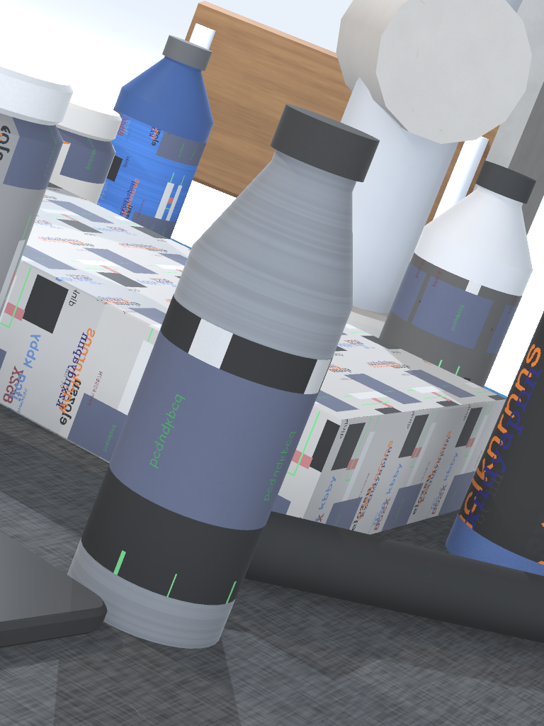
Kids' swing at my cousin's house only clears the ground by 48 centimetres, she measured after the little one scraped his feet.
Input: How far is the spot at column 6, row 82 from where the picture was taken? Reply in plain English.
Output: That's 60.5 centimetres.
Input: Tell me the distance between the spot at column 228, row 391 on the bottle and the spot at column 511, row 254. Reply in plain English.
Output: 45.7 centimetres or so.
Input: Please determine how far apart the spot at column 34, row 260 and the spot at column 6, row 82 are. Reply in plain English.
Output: The distance is about 13 centimetres.
